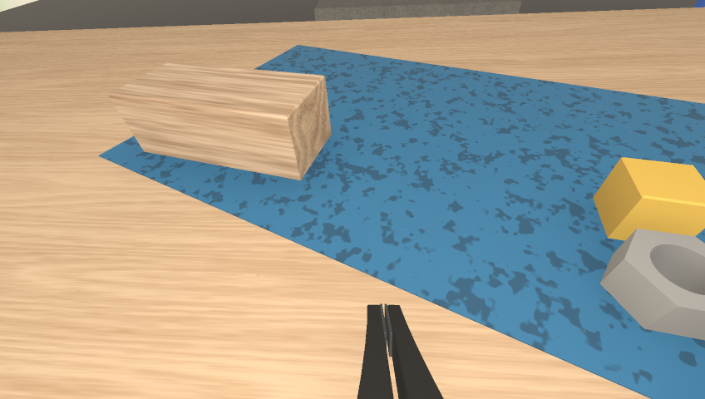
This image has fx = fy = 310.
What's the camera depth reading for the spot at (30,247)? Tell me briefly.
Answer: 17.8 centimetres or so.
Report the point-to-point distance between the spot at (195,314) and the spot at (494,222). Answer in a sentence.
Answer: It comes to 16.2 centimetres.
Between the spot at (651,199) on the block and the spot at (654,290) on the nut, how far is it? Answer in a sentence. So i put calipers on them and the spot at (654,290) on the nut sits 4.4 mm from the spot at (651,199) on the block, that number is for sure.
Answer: That 4.4 mm doesn't fit this picture. I'd estimate 4.4 centimetres.
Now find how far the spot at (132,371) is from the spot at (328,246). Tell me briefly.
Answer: Around 9.9 centimetres.
